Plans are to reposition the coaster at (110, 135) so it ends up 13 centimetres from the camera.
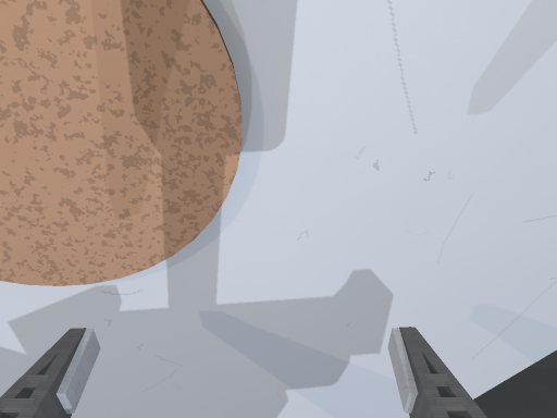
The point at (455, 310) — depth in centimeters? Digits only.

15.7

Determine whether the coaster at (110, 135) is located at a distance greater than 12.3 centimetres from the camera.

no

